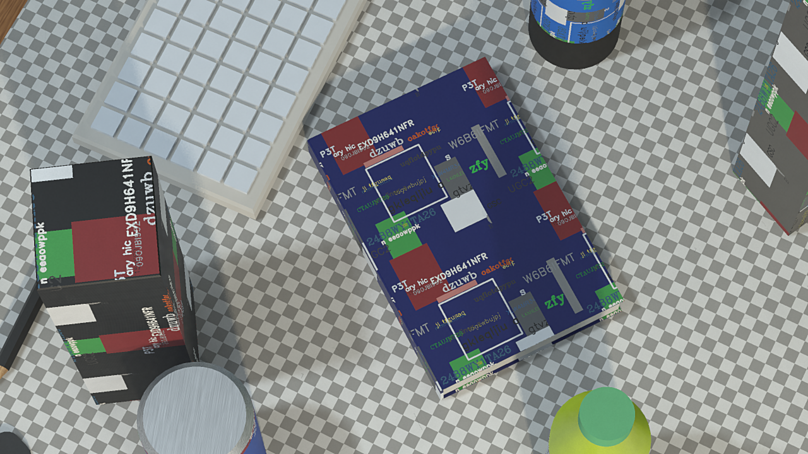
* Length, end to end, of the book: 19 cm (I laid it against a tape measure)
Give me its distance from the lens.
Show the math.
Actual size = 19.0 cm (from the question)
Edges: (398, 97), (534, 354)
Size in the image = √((534 − 398)² + (354 − 97)²) = 291 px
Focal length ≈ 2230 px
Depth = focal length × actual size / size in the image = 2230 × 19.0 / 291 = 145.6 cm
